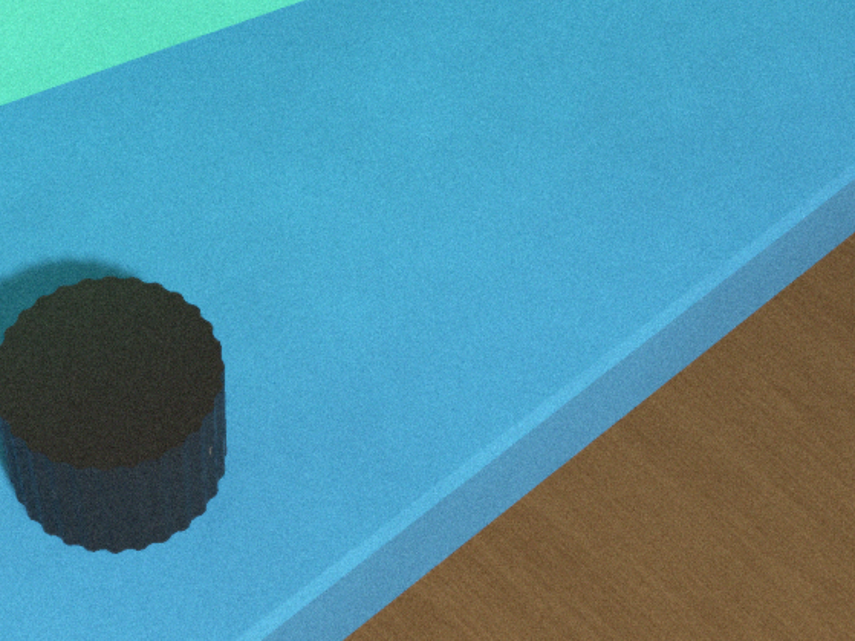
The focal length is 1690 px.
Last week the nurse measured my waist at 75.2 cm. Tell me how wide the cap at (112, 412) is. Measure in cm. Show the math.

Depth ~ 27.9 cm
Opposite edges: (1, 428), (224, 400)
Size in the image = sqrt((224 - 1)**2 + (428 - 400)**2) = 225 px
Actual size = depth * size in the image / focal length = 27.9 * 225 / 1690 = 3.7 cm
